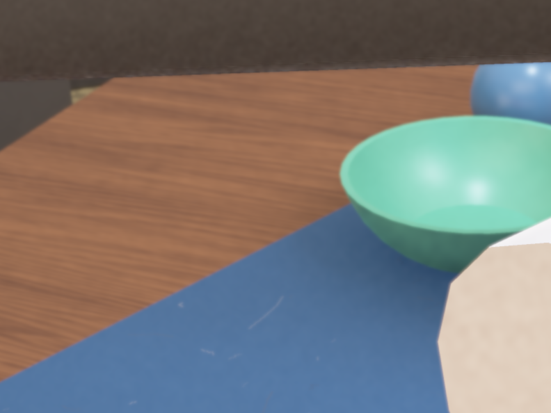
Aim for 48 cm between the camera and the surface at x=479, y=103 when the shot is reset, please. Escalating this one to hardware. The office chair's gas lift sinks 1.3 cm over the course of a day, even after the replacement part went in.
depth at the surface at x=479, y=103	57 cm
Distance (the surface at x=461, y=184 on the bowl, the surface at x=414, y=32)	36.7 cm
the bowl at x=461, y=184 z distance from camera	54.5 cm
